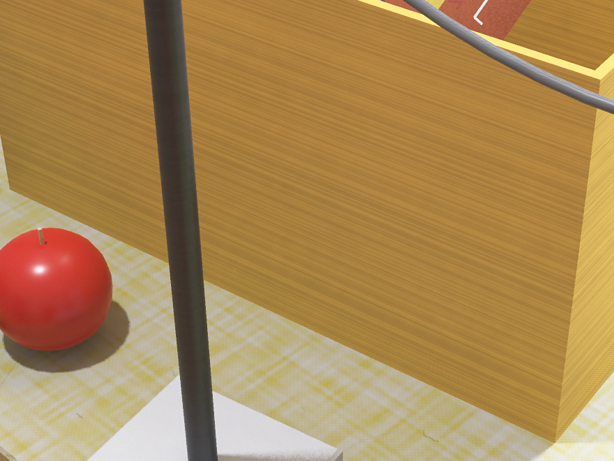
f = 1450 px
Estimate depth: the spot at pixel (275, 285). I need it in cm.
82.8cm
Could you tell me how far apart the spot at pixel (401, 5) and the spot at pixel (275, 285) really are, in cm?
17.5cm
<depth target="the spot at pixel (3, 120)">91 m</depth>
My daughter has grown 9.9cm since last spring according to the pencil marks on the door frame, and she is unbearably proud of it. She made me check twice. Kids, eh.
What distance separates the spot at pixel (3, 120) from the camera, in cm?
That 91 m doesn't fit this picture. I'd estimate 91cm.
